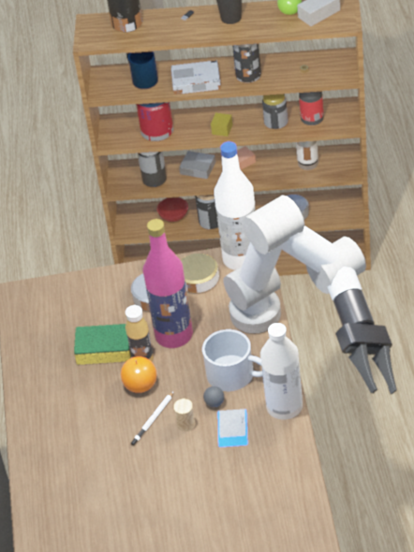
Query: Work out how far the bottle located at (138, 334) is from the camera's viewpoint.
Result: 3.21 m
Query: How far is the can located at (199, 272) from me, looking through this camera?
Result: 3.39 m
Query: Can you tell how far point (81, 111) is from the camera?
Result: 5.3 m
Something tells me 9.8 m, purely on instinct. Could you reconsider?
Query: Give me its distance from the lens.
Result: 5.3 m
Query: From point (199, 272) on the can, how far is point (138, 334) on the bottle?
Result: 0.24 m
